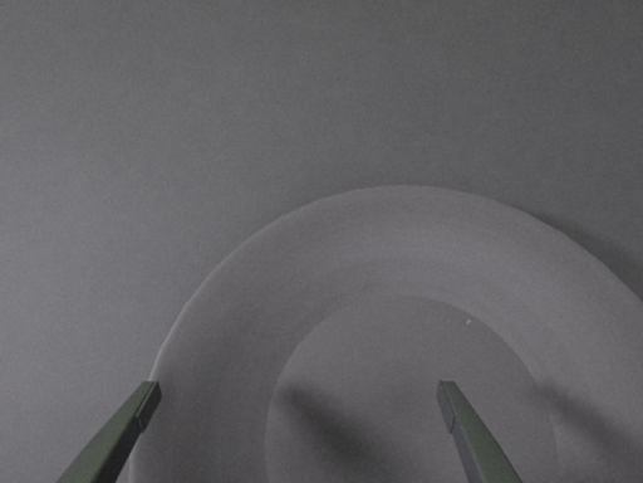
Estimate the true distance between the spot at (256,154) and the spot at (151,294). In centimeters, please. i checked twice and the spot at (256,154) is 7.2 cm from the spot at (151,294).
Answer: The stated value is 7.2 cm.
